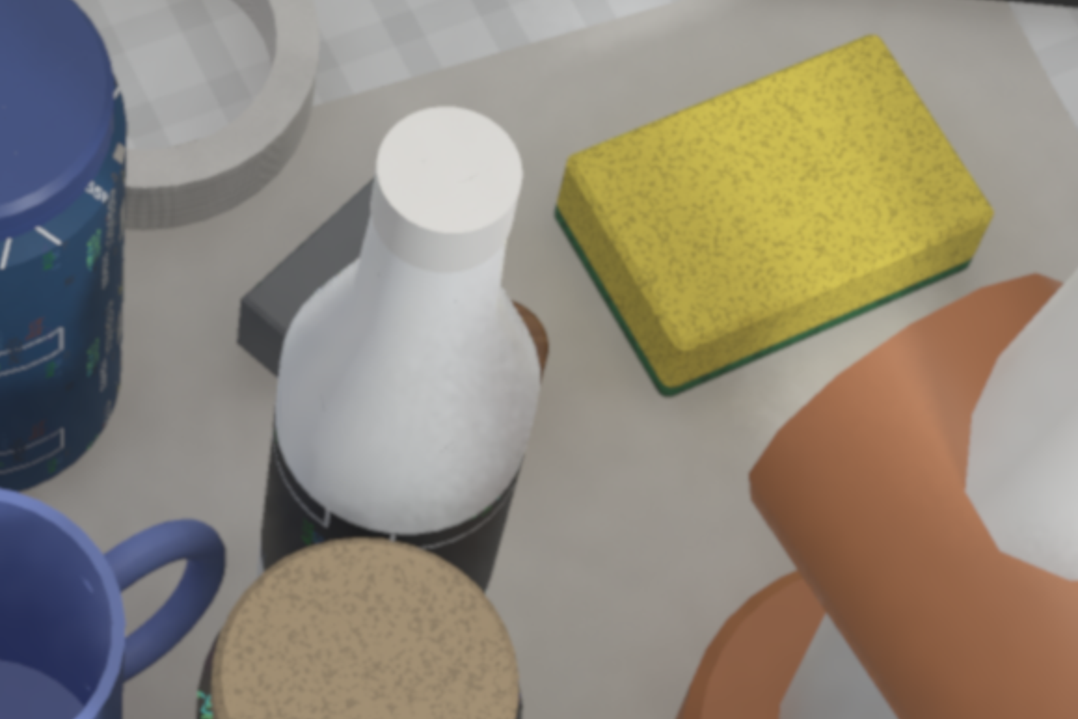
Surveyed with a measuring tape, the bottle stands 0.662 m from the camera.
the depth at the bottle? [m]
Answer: 0.662
